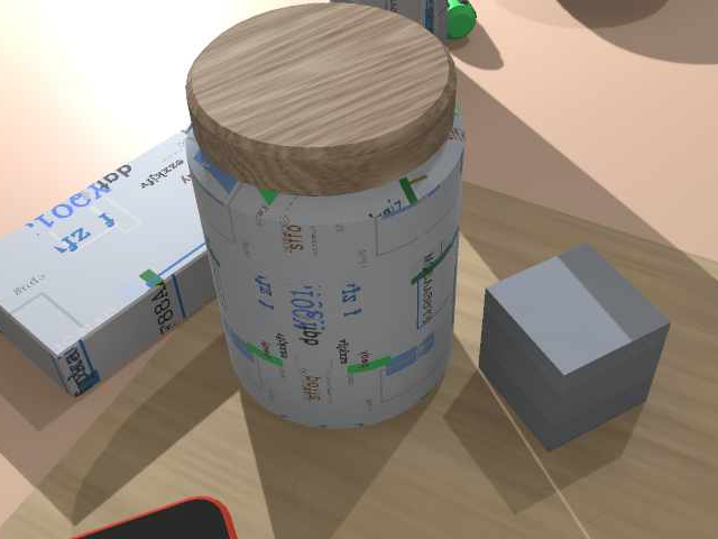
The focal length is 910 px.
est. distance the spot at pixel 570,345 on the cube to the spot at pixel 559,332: 0.5 centimetres
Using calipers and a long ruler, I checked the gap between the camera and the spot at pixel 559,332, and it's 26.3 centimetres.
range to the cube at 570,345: 26 centimetres
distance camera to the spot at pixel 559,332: 26.3 centimetres
